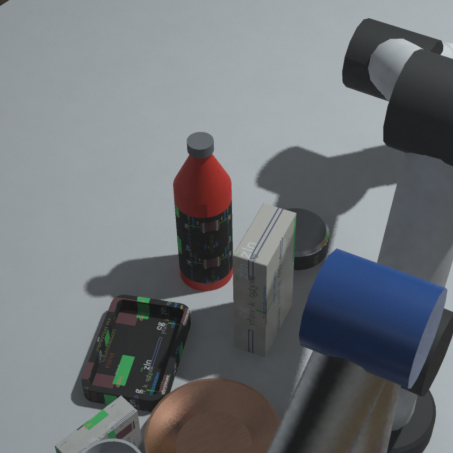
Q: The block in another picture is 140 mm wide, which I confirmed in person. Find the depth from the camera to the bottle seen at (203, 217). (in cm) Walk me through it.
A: Actual size ~ 6.5 cm
Opposite edges: (175, 212), (231, 210)
Apparent size = sqrt((231 - 175)**2 + (212 - 210)**2) = 56 px
Focal length ~ 970 px
Distance = focal length * actual size / apparent size = 970 * 6.5 / 56 = 112.6 cm
